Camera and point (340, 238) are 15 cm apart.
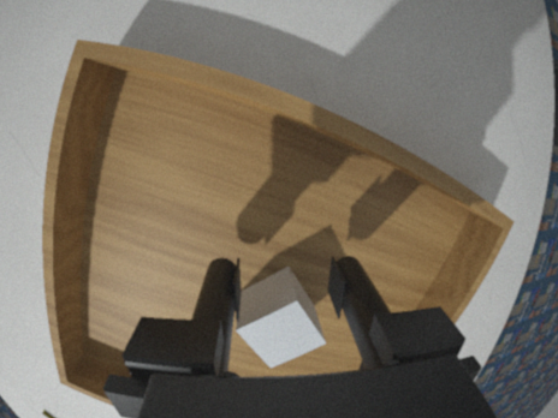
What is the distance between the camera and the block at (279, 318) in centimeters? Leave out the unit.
12.3

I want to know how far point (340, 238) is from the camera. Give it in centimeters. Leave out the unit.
15

